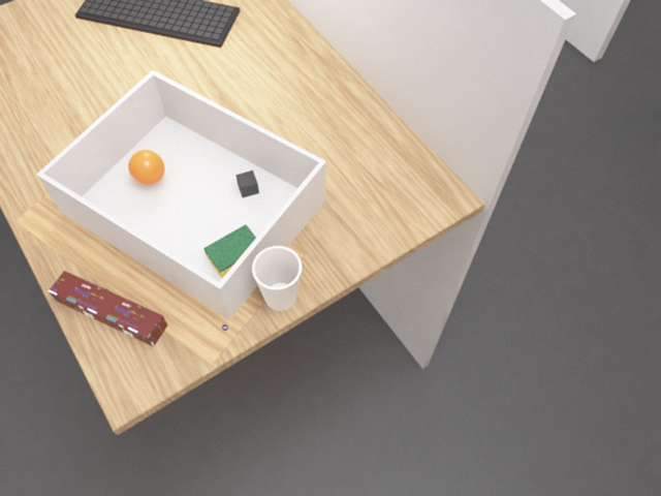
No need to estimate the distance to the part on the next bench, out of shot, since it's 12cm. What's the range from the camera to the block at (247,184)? 117.9cm
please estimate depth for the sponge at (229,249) 111.5cm
